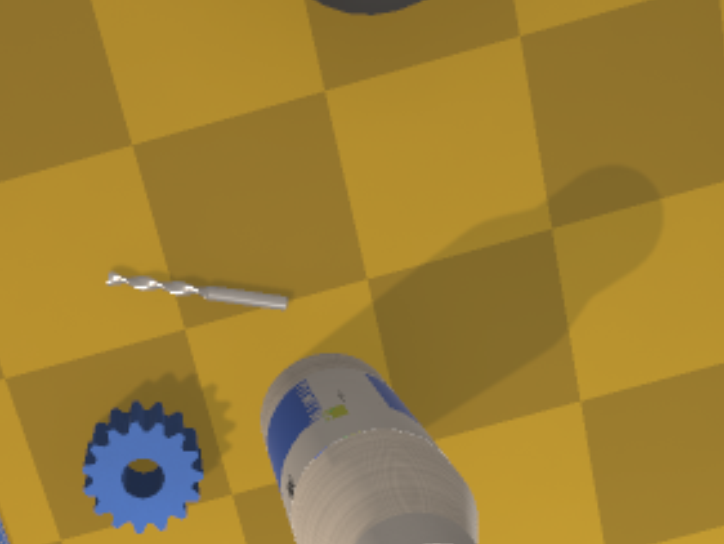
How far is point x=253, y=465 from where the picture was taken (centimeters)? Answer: The camera is separated from point x=253, y=465 by 26.7 cm.
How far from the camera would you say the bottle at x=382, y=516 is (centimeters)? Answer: Measured from the camera, the bottle at x=382, y=516 is 18.1 cm away.
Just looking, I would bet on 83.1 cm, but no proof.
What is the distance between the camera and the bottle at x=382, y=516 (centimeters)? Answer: Relative to the camera, the bottle at x=382, y=516 sits at a depth of 18.1 cm.
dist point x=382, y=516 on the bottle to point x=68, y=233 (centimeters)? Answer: Point x=382, y=516 on the bottle and point x=68, y=233 are 12.5 cm apart.
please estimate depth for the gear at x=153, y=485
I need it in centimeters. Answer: The gear at x=153, y=485 has a depth from the camera of 24.9 cm.
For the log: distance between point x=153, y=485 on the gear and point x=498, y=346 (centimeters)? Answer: Measured in 3D, the distance from point x=153, y=485 on the gear to point x=498, y=346 is 11.6 cm.
